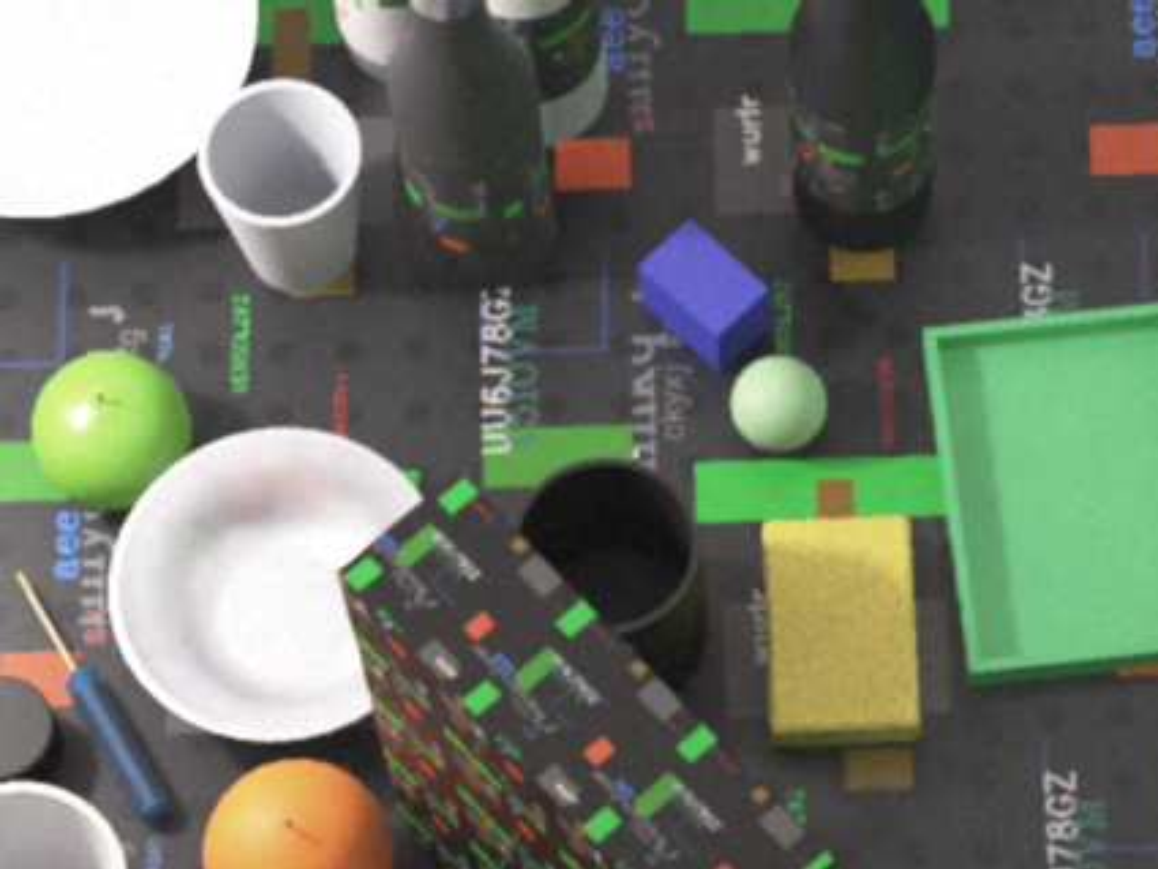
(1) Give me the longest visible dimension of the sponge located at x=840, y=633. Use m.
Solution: 0.1
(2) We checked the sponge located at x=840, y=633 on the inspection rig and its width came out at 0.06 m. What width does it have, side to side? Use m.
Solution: 0.06
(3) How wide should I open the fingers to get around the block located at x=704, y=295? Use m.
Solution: 0.04
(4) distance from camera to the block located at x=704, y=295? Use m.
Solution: 2.1
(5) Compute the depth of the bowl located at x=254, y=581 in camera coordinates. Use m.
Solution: 2.09
